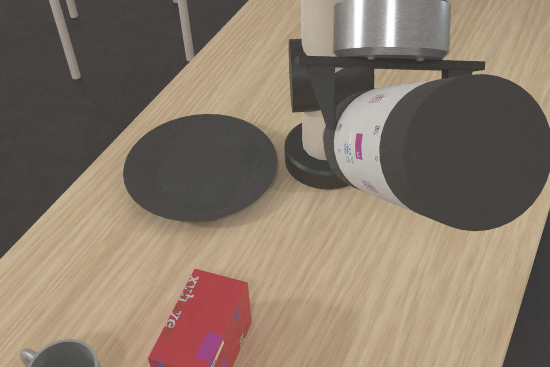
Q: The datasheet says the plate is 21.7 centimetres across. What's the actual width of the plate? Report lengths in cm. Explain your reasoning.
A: True size = 21.7 cm (given)
Answer: 21.7 cm
